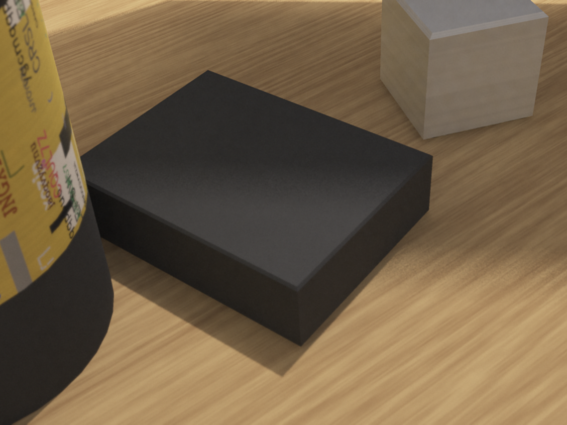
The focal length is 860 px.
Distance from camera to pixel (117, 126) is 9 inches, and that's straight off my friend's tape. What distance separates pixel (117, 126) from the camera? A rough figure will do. 9 inches
